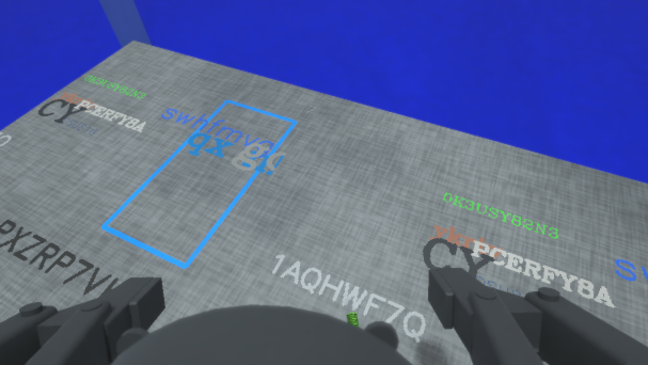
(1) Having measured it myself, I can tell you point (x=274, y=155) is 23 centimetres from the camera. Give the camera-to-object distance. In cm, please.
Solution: The camera depth at point (x=274, y=155) is 23 centimetres.
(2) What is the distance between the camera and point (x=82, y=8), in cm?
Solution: Point (x=82, y=8) is at a depth of 193.4 centimetres.
